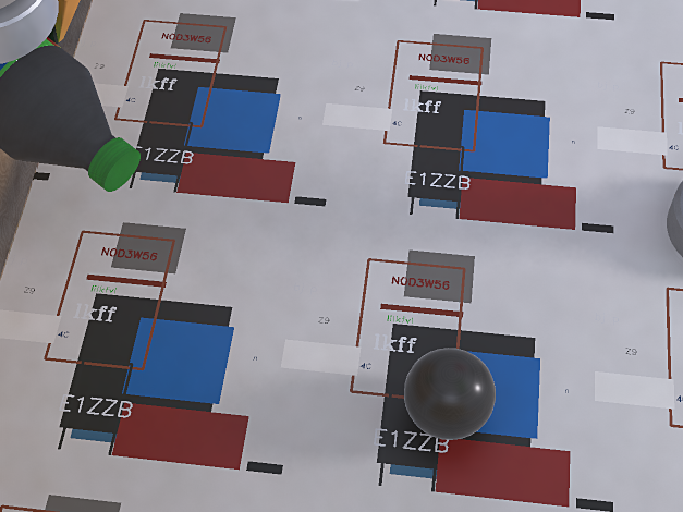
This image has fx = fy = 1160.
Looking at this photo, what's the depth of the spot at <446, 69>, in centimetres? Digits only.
105.6

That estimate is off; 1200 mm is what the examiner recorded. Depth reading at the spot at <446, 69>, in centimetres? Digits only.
120

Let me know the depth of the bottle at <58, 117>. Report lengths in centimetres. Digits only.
75.7

